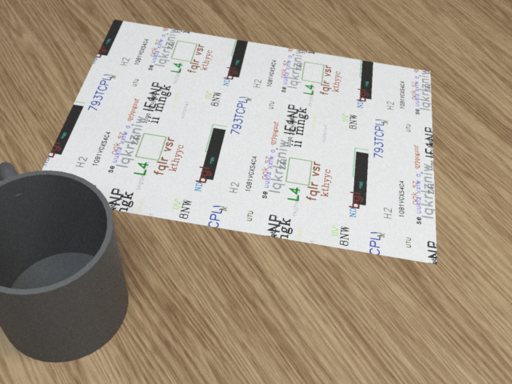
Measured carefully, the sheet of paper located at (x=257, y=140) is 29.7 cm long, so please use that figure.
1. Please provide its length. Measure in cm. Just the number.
29.7
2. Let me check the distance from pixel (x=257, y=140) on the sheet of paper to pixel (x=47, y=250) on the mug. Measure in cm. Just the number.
18.3
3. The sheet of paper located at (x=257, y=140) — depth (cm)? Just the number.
48.6
